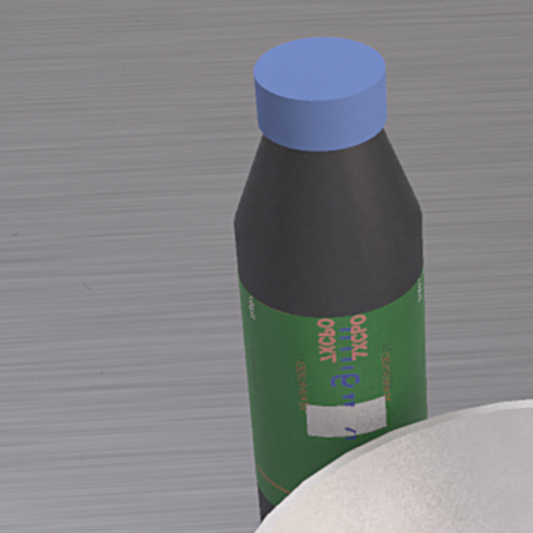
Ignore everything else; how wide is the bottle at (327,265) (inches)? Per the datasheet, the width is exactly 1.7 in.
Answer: 1.7 in
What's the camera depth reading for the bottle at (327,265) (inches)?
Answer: 17.7 in
